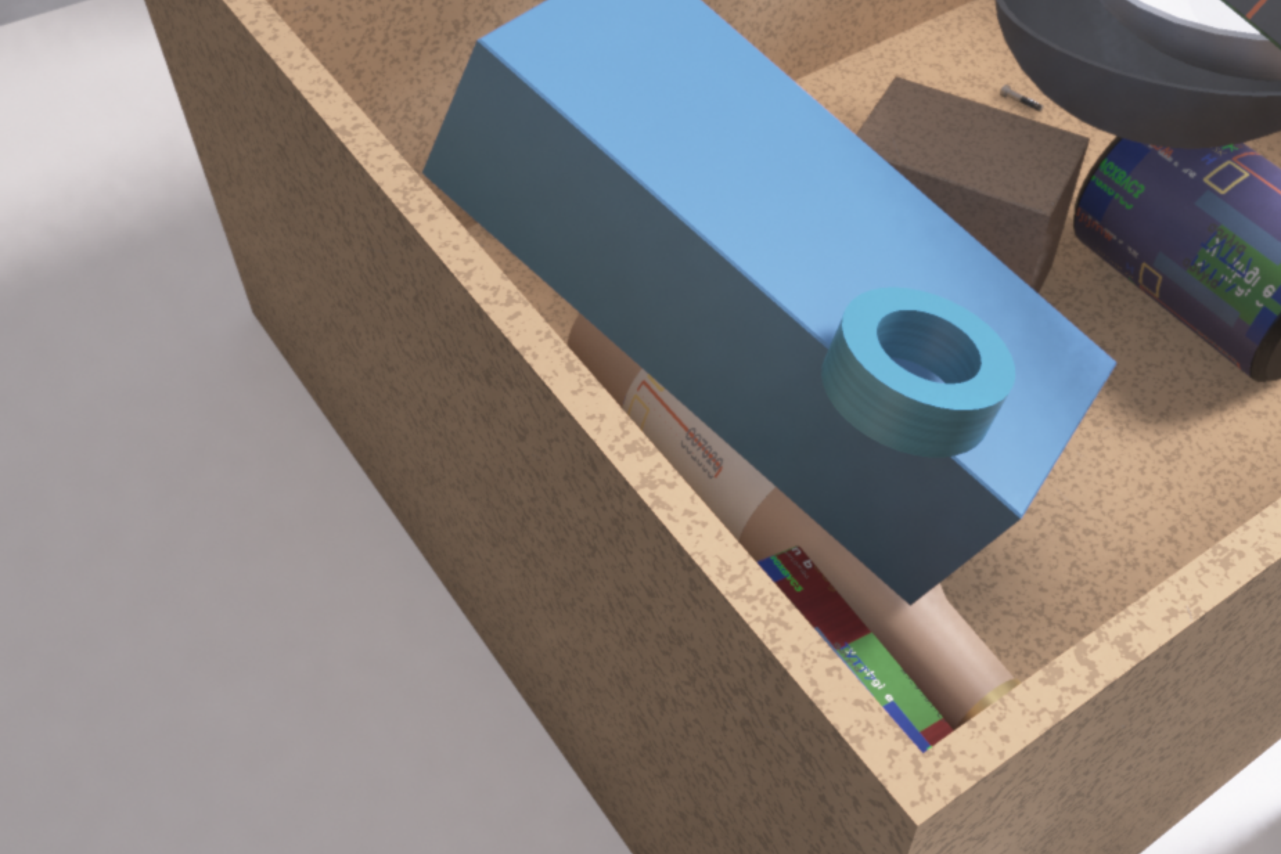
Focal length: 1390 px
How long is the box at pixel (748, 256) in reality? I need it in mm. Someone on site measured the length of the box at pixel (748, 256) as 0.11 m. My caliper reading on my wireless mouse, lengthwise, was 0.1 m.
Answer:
110 mm
